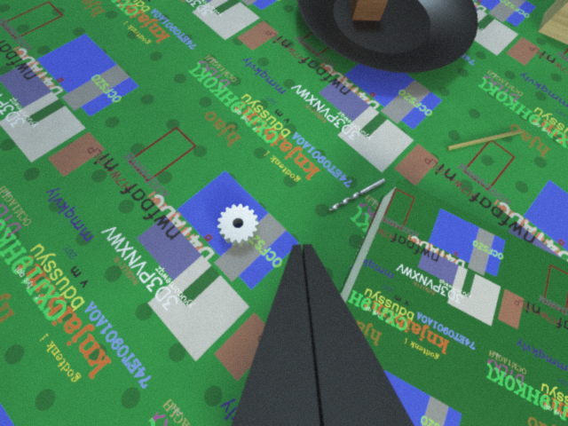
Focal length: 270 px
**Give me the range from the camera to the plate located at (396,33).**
The plate located at (396,33) sits about 0.266 m away.

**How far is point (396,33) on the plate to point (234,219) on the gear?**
approx 0.242 m

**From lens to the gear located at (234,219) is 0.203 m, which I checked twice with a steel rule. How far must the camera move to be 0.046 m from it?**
That comes to 0.157 m.

